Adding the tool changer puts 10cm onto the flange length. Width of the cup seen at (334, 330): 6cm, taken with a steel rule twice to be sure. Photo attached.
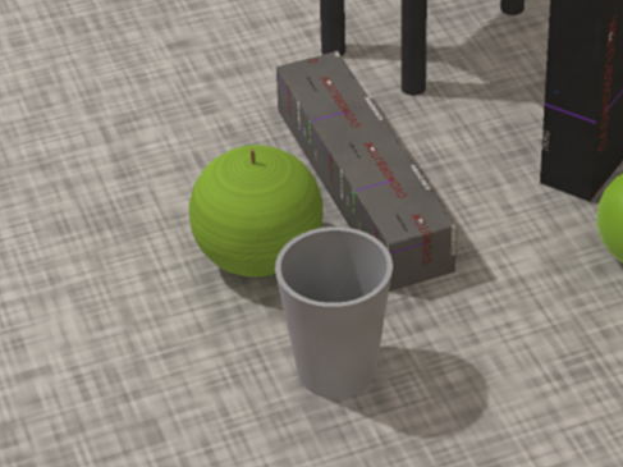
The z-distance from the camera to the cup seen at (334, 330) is 113cm.
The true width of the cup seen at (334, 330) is 6cm.
